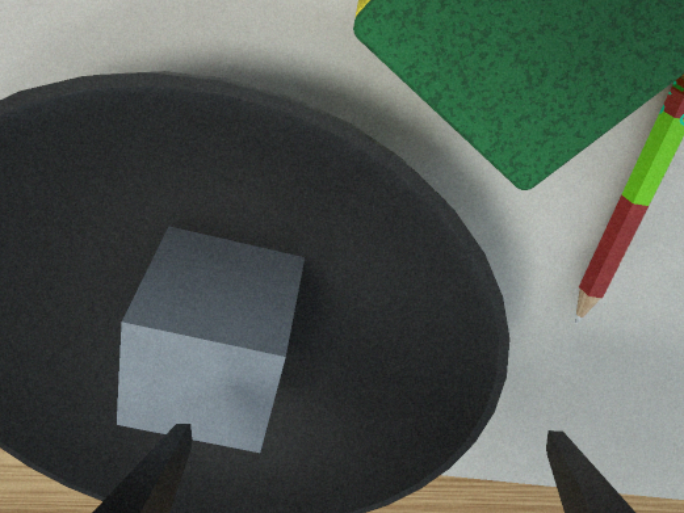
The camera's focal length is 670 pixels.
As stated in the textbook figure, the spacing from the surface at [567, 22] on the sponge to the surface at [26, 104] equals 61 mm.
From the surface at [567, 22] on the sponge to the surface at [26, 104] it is 61 mm.
